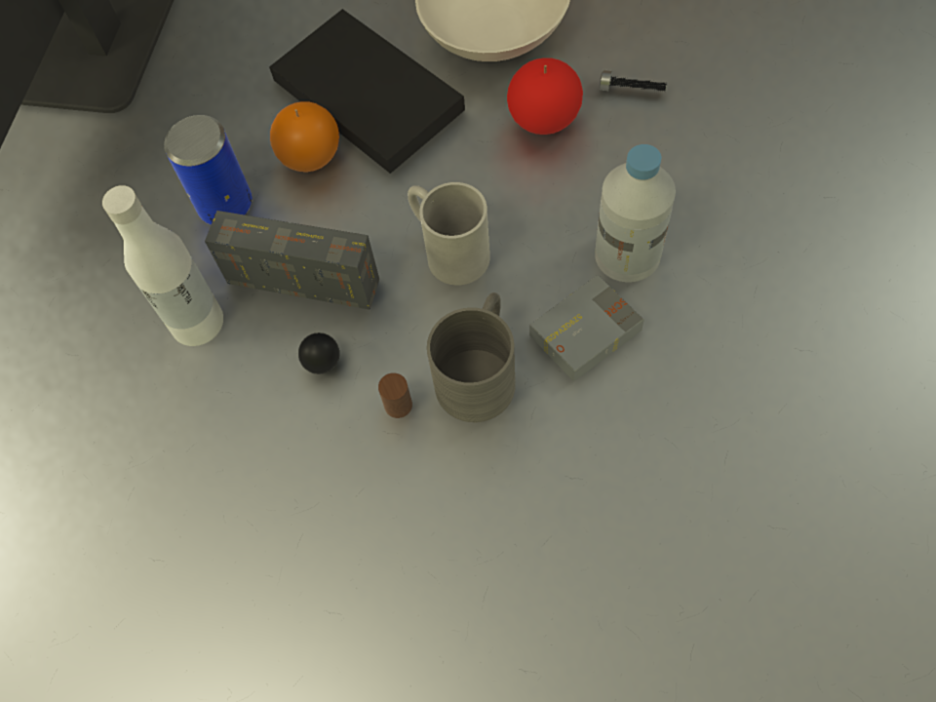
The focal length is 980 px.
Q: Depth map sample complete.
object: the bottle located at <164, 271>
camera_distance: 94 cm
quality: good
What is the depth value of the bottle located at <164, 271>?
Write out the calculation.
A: Depth ≈ 94.0 cm (your figure)
No estimate is needed, so the answer is 94.0 cm.
